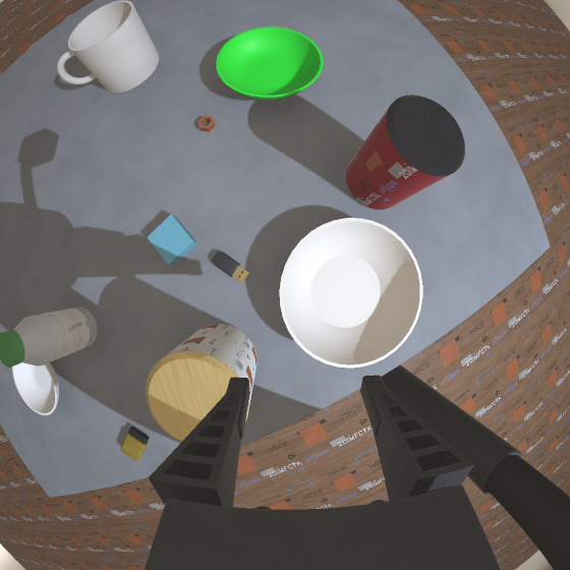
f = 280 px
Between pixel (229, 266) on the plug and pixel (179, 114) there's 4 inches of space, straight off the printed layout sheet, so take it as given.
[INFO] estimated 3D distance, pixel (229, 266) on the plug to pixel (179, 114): 4 inches
